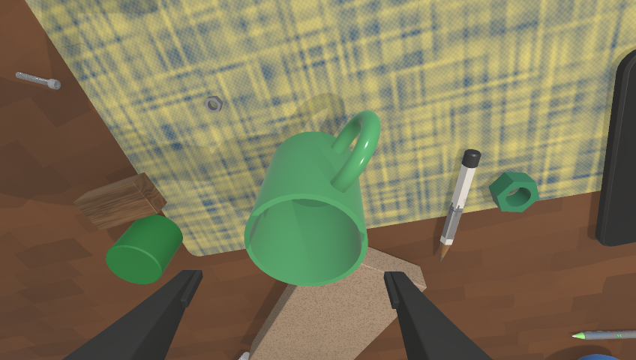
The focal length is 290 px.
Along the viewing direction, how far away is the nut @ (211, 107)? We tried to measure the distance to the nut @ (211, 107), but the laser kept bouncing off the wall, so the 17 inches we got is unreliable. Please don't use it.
8 inches.
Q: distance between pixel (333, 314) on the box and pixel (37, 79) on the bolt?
11 inches.
